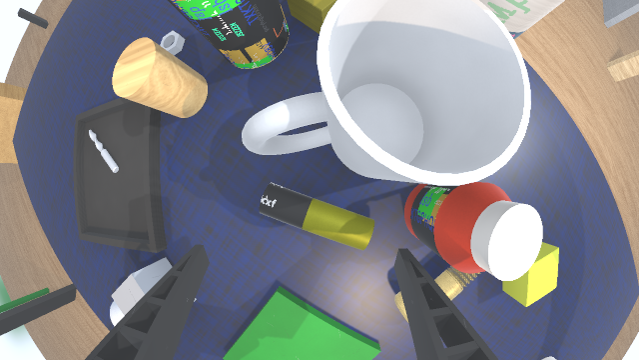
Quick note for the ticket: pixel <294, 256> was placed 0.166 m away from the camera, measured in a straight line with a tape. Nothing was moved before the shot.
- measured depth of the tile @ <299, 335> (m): 0.158
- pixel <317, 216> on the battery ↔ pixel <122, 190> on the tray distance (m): 0.179
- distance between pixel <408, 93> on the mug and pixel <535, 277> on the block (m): 0.163
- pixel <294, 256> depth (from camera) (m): 0.166
